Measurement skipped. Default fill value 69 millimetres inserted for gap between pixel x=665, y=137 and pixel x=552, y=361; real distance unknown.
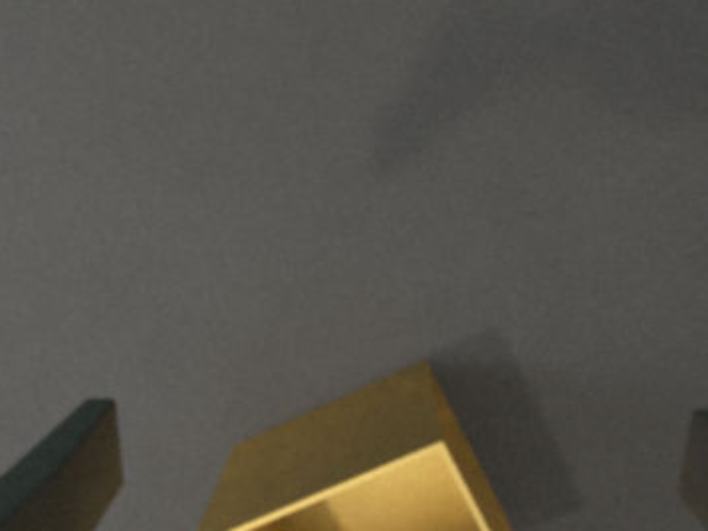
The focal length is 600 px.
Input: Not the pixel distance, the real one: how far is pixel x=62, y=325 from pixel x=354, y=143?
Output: 146 millimetres
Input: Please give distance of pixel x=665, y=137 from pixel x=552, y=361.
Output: 97 millimetres
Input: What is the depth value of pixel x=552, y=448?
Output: 258 millimetres
